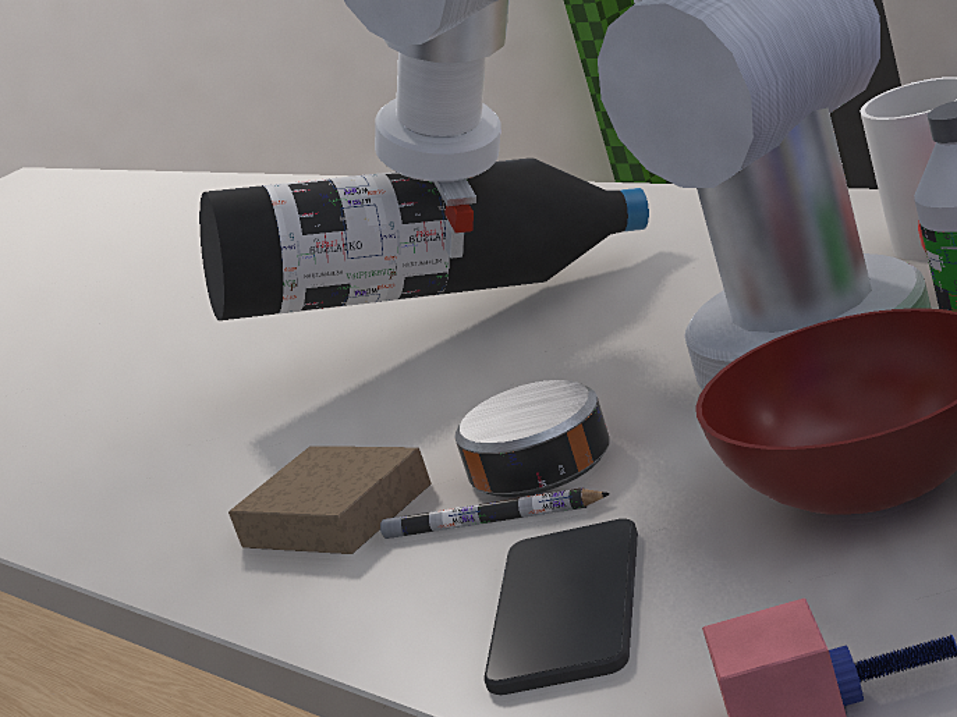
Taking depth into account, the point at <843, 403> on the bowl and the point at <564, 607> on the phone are 202 millimeters apart.
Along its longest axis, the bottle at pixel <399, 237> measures 316 millimeters.
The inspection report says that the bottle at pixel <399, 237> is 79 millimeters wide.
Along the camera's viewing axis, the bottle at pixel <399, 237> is 1327 millimeters out.
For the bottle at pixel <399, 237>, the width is 79 millimeters.
